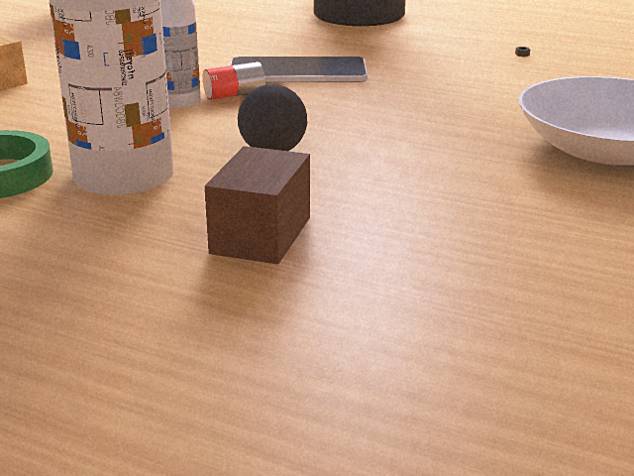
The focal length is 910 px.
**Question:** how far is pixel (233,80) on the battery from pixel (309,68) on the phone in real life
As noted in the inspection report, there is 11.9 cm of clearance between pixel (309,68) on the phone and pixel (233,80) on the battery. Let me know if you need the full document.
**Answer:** 11.9 cm

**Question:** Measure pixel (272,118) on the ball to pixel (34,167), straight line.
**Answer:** around 20.9 cm

